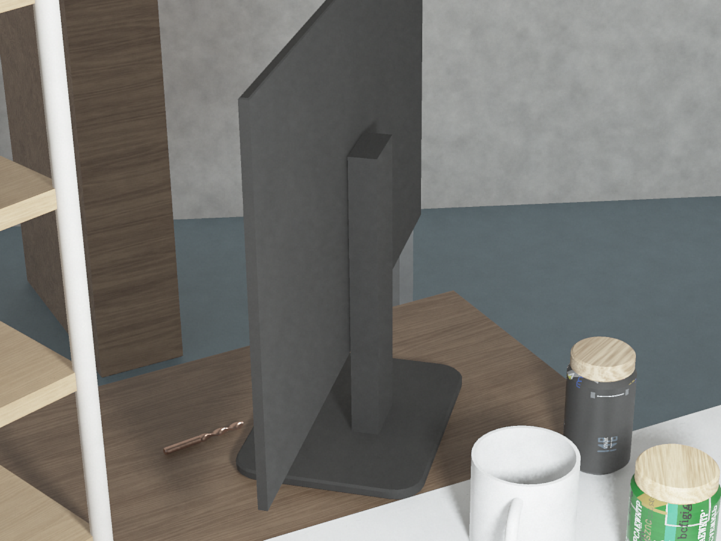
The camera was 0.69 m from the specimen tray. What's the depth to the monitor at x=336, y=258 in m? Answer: ~1.3 m
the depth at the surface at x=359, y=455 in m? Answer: ~1.4 m
